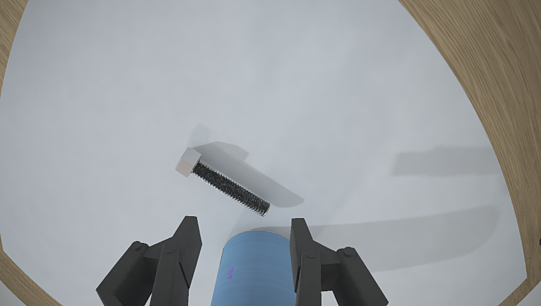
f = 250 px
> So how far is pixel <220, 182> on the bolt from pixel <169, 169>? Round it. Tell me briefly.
They're about 0.04 meters apart.
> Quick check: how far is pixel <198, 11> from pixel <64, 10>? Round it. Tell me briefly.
0.13 meters
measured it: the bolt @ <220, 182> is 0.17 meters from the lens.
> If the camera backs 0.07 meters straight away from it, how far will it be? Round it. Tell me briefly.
That comes to 0.24 meters.
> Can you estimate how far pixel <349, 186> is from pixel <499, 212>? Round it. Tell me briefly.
0.22 meters
